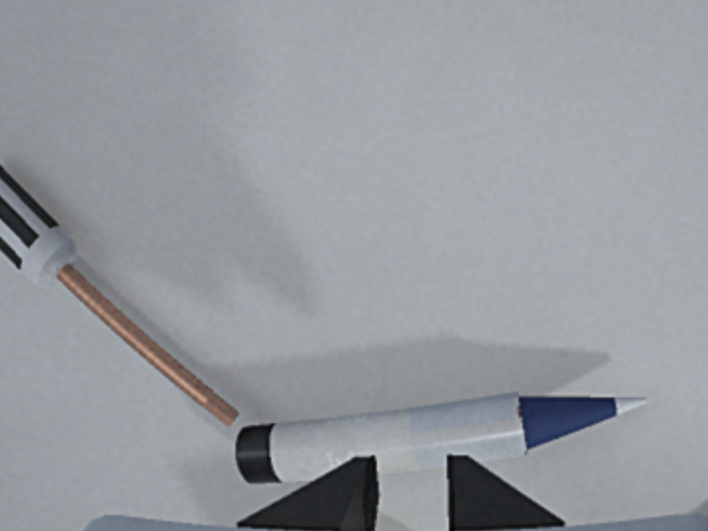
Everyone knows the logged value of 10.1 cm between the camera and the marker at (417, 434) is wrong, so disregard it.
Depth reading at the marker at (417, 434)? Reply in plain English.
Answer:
The distance between the lens and the marker at (417, 434) is 16.9 cm.
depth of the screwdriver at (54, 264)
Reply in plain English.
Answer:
The screwdriver at (54, 264) is at a depth of 17.8 cm.
